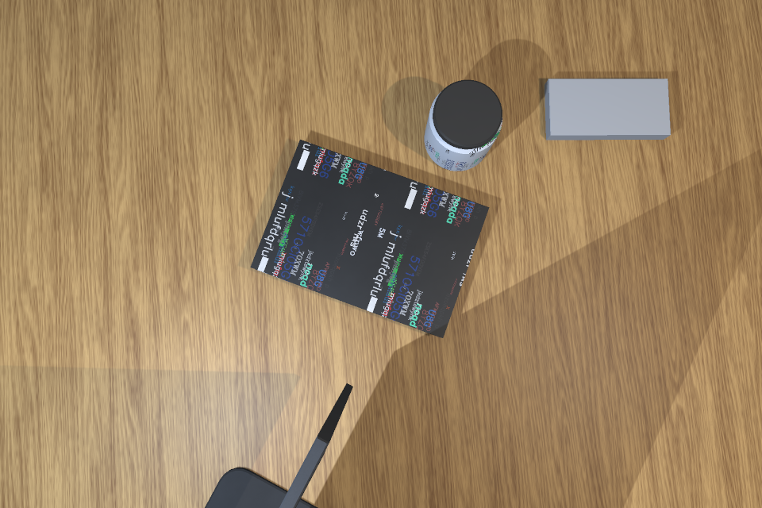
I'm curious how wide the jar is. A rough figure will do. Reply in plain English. The width across the jar works out to 8 cm.
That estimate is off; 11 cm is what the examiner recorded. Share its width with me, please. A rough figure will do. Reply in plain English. Width-wise, the jar comes in at 11 cm.
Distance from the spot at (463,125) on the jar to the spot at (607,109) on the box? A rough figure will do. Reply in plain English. From the spot at (607,109) on the box to the spot at (463,125) on the jar it is 30 cm.
